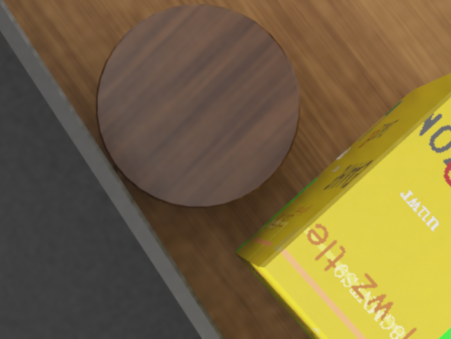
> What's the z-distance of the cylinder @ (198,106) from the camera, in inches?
14
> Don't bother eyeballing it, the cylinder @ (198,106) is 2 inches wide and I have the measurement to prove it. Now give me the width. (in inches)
2
